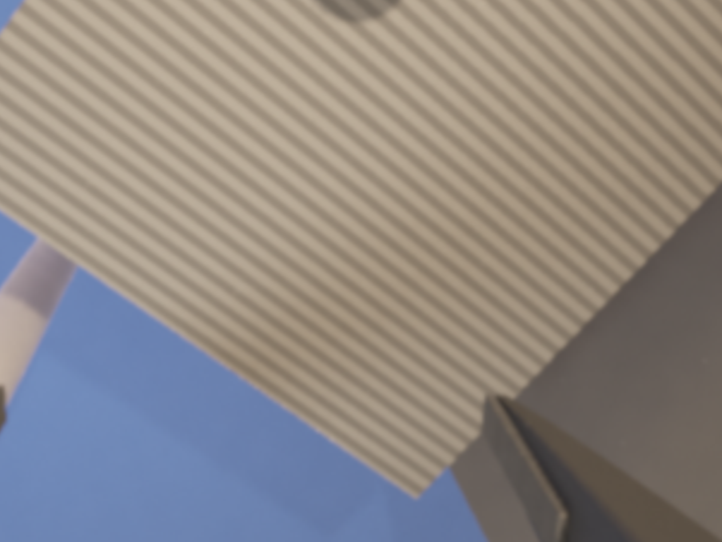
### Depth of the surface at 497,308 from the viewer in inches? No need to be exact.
24

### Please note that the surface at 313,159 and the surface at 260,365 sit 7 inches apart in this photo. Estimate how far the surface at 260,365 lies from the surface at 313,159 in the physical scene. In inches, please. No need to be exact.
7

